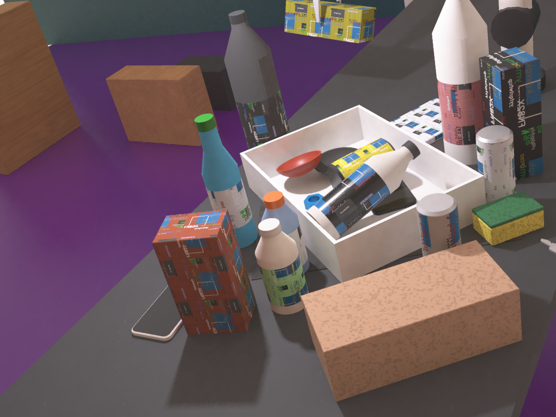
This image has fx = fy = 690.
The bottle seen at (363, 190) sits 107 cm from the camera.
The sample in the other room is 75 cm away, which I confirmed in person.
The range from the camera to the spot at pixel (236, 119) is 375 cm.
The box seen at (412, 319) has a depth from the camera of 80 cm.
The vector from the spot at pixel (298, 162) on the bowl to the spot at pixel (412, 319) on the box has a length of 56 cm.
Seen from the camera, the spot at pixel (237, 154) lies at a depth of 338 cm.
